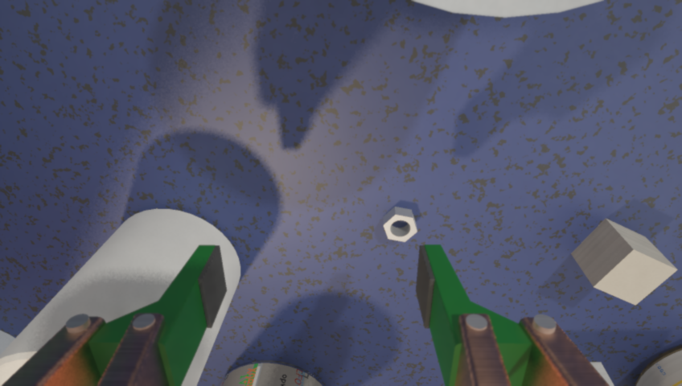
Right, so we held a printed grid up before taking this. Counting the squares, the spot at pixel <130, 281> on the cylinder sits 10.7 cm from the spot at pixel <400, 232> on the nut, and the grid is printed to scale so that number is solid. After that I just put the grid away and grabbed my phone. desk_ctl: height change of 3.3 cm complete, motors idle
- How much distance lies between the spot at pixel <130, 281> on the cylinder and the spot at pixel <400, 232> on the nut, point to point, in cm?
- 10.7 cm.
